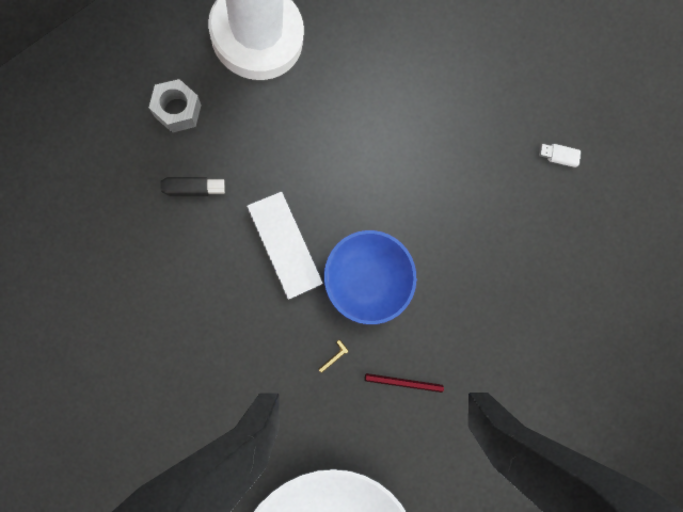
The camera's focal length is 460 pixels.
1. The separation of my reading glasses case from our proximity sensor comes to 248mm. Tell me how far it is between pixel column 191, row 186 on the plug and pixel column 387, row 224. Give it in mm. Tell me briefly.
About 189mm, straight-line.
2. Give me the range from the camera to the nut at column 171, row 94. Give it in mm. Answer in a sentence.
The camera is 424mm from the nut at column 171, row 94.
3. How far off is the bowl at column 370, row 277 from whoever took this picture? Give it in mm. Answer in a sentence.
It's 439mm away.
